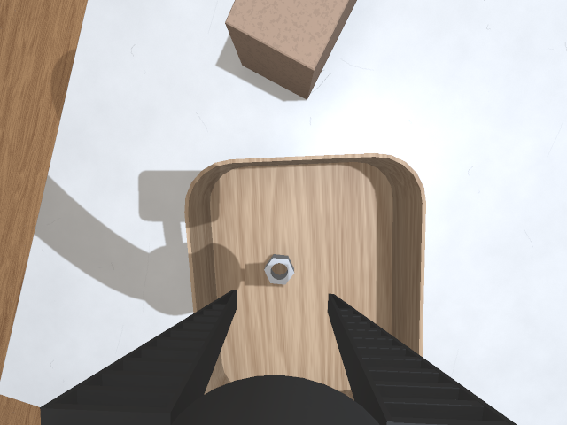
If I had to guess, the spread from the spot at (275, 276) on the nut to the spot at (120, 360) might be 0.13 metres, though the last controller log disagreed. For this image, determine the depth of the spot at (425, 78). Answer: 0.246 metres.
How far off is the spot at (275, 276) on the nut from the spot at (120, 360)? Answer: 0.178 metres.
